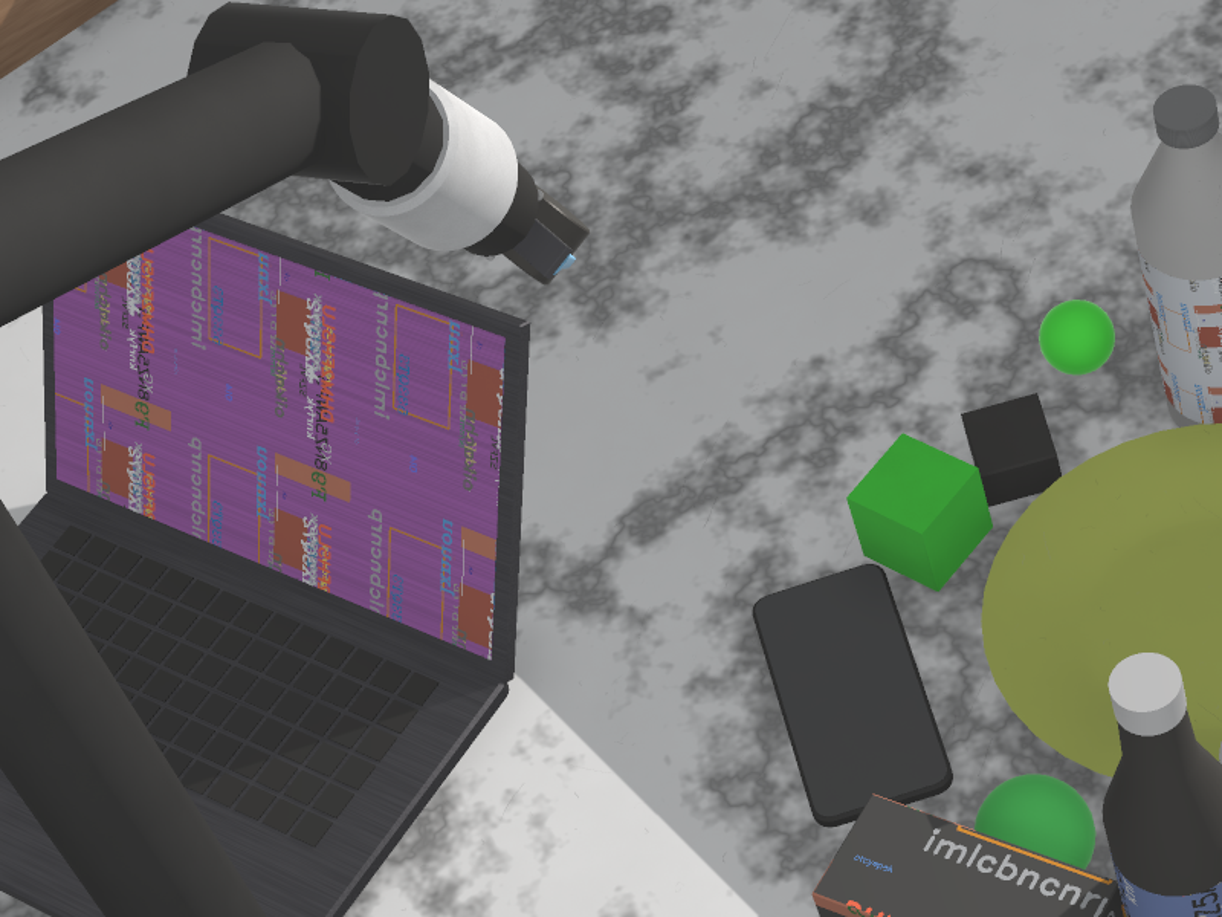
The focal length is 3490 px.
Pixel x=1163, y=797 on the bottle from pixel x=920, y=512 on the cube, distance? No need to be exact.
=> 0.3 meters
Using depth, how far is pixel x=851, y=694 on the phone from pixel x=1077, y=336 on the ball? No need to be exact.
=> 0.2 meters
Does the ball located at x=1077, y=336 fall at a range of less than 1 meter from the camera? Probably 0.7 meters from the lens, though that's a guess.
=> no
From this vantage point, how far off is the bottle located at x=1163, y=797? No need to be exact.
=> 1.5 meters
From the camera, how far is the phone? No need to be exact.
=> 1.7 meters
